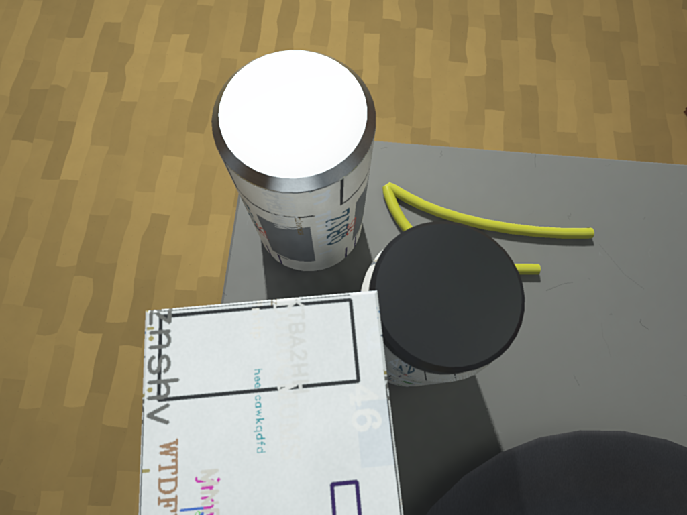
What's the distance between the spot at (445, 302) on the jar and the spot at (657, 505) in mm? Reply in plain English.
Estimated: 187 mm.
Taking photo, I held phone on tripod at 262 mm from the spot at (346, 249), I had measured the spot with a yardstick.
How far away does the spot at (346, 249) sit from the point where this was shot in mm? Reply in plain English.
You said it's 262 mm.
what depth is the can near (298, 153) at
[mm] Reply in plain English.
The camera is 169 mm from the can near (298, 153).
